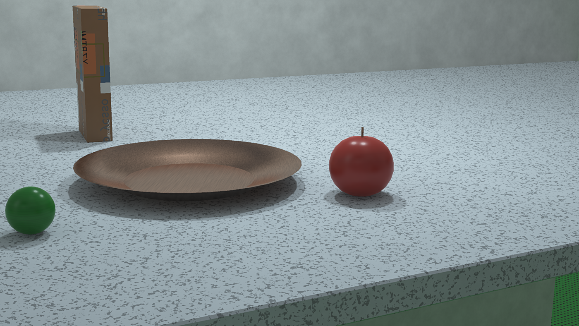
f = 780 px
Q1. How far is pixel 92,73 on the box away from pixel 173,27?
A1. 60.9 cm

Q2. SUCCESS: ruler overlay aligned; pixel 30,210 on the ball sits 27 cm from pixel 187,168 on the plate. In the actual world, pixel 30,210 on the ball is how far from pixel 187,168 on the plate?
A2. 27 cm

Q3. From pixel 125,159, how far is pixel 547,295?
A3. 177.8 cm

